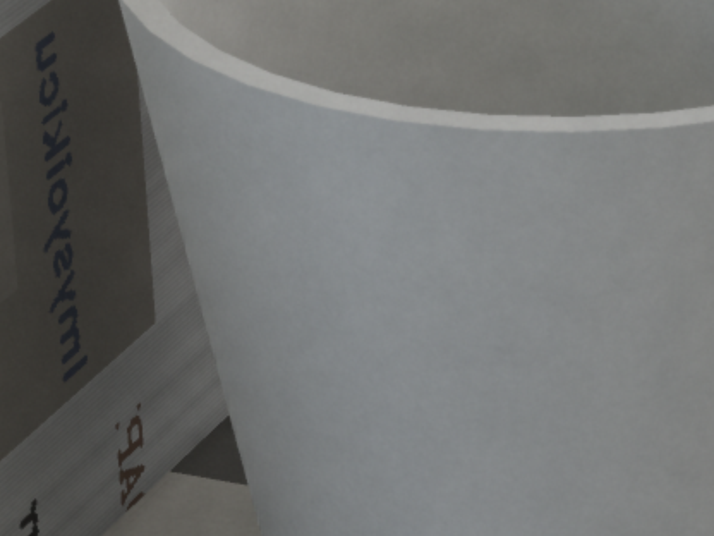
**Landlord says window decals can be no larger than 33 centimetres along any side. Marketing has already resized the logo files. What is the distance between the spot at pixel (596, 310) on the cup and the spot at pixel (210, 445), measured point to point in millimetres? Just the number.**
109

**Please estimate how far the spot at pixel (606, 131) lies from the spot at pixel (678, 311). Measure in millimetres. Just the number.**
21

